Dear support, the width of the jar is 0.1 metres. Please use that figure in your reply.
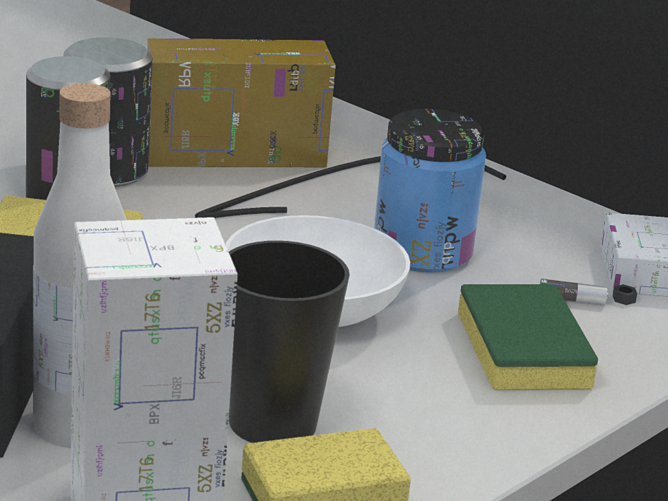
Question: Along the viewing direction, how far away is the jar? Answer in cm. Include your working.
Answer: Physical size = 10.0 cm (given)
Edges: (378, 185), (480, 195)
Size in the image = sqrt((480 - 378)**2 + (195 - 185)**2) = 102 px
Focal length ~ 1730 px
Distance from the camera = focal length * physical size / size in the image = 1730 * 10.0 / 102 = 169.6 cm
